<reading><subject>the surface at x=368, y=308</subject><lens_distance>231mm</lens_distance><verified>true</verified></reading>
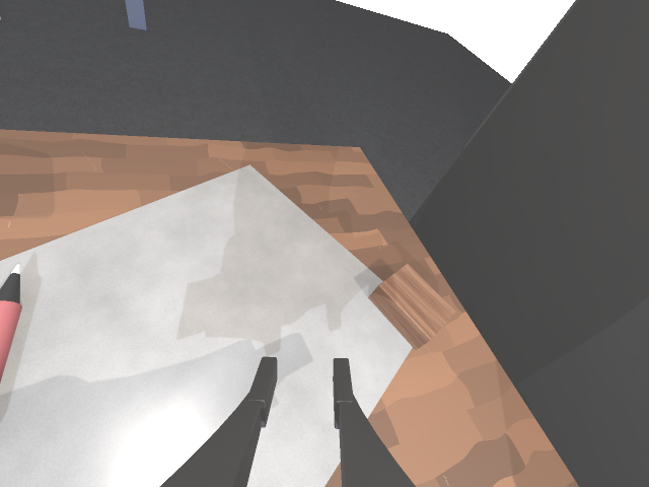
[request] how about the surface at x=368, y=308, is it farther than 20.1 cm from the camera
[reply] Yep.
